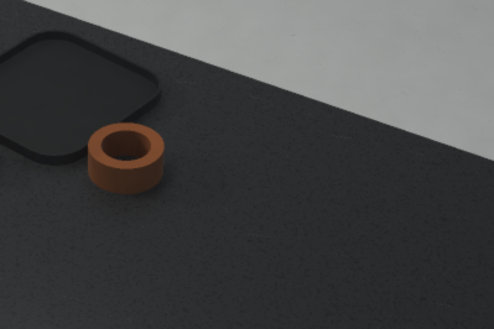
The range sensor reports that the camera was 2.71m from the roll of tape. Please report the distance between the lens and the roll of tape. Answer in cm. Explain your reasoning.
Depth ≈ 271.0 cm (from the question)
Answer: 271.0 cm
